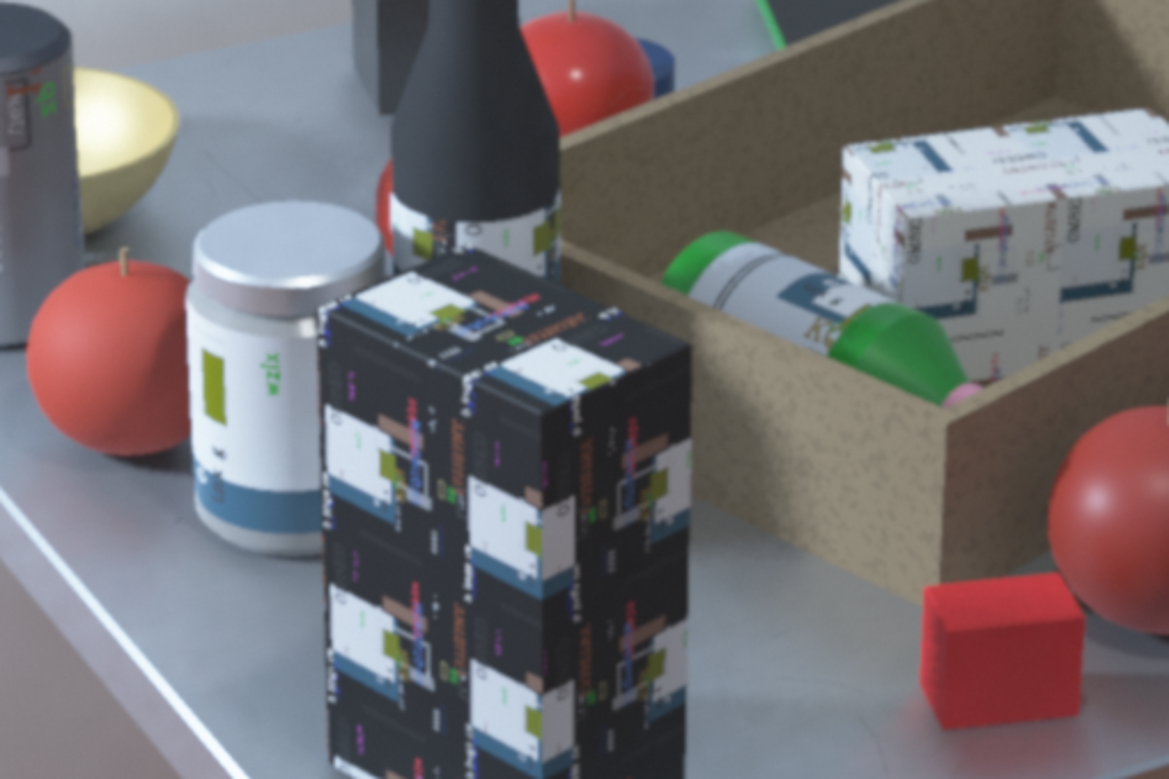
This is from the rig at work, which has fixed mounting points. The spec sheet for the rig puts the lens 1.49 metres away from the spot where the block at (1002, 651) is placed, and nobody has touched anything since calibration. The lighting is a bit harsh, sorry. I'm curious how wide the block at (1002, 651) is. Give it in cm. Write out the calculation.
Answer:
Depth: about 149.0 cm (your figure)
Endpoints: (922, 659), (1081, 643)
Size in pixels = sqrt((1081 - 922)^2 + (659 - 643)^2) = 160 px
Focal length: about 4220 px
Actual size = depth * size in pixels / focal length = 149.0 * 160 / 4220 = 5.6 cm
